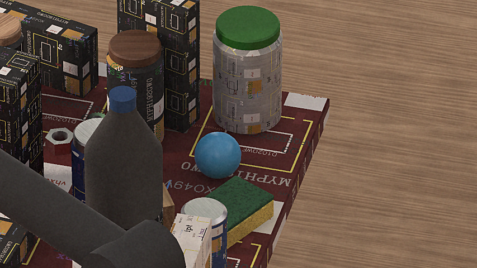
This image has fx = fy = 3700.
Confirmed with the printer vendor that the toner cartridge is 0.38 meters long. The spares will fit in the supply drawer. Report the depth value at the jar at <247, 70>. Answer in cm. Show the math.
Actual span ≈ 8.4 cm
Opposite edges: (212, 70), (282, 70)
Span in pixels = 282 - 212 = 70 px
Depth = focal length · actual span / span in pixels = 3700 · 8.4 / 70 = 444.0 cm
